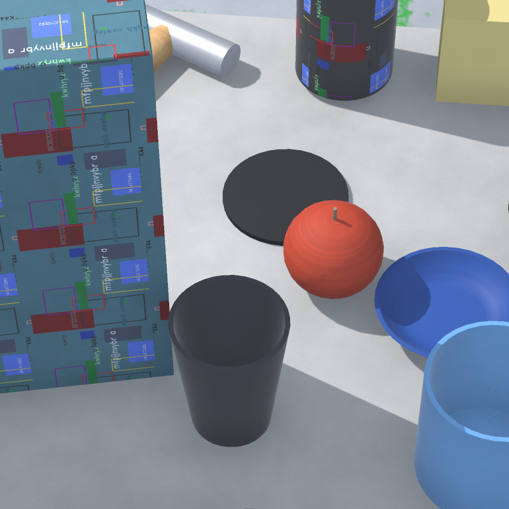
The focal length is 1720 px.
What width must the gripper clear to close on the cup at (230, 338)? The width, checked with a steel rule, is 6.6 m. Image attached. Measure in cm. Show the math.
6.6 m can't be right, so I'll go by the picture.
Distance ~ 100.7 cm
Edges: (173, 348), (280, 371)
Span in pixels = sqrt((280 - 173)**2 + (371 - 348)**2) = 109 px
True span = distance * span in pixels / focal length = 100.7 * 109 / 1720 = 6.4 cm
